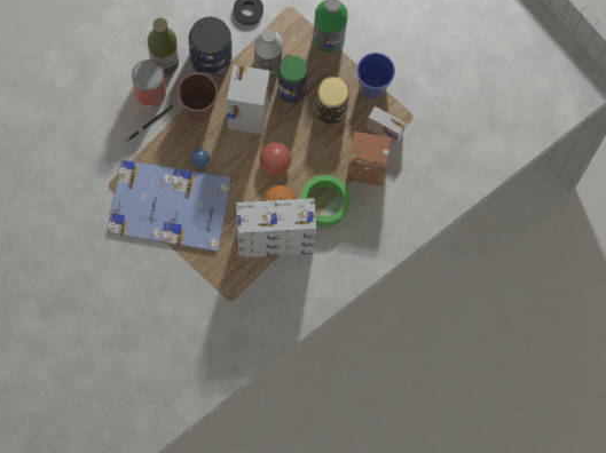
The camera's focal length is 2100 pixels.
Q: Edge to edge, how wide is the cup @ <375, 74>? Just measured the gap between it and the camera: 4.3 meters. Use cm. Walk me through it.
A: Distance = 430.0 cm (your figure)
Opposite edges: (357, 75), (393, 75)
Span in pixels = 393 - 357 = 36 px
Physical span = distance · span in pixels / focal length = 430.0 · 36 / 2100 = 7.4 cm
